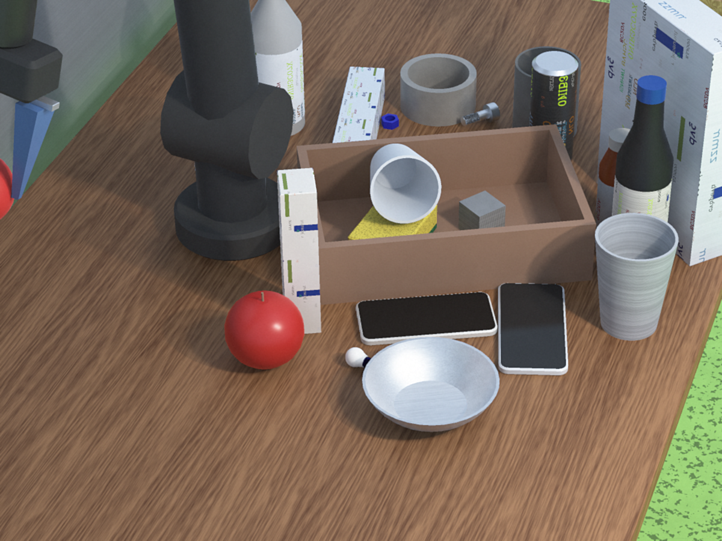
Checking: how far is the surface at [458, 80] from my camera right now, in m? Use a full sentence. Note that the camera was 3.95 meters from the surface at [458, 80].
Measured from the camera, the surface at [458, 80] is 3.95 meters away.
